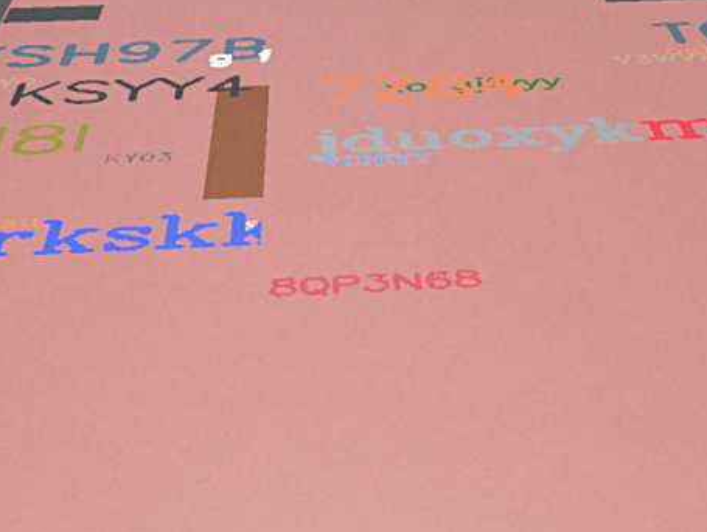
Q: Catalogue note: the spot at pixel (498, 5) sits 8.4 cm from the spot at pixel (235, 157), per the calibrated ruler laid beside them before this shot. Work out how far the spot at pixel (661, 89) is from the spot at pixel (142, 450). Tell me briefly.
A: 12.7 cm
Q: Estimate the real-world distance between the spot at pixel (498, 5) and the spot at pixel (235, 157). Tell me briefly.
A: 8.4 cm
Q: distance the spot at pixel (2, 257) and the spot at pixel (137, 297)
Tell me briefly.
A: 2.4 cm
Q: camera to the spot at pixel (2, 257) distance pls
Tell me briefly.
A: It's 20.8 cm away.
